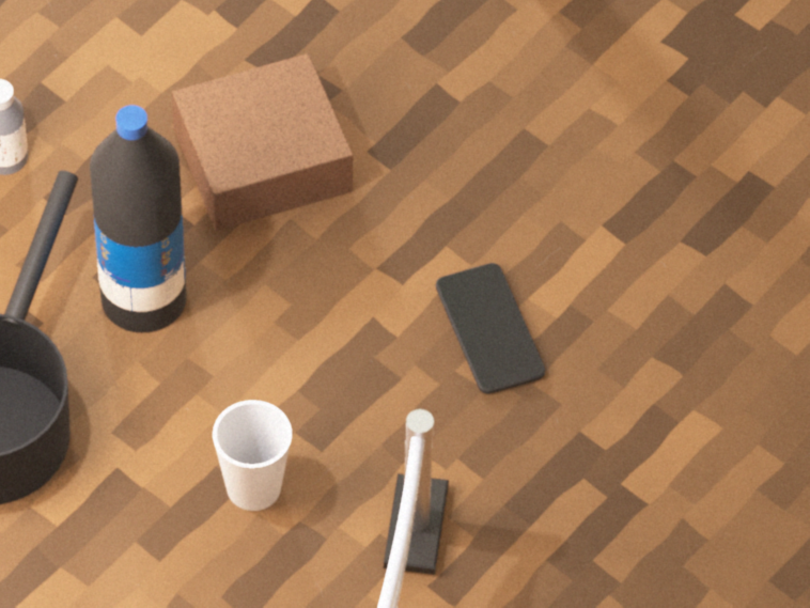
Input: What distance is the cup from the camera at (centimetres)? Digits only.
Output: 398
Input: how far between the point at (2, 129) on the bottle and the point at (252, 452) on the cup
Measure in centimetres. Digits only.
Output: 44
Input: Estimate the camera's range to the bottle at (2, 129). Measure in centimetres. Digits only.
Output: 414
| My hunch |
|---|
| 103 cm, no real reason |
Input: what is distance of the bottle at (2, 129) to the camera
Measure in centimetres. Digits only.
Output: 414
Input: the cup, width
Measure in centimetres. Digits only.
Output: 7
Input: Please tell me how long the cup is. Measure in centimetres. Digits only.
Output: 11
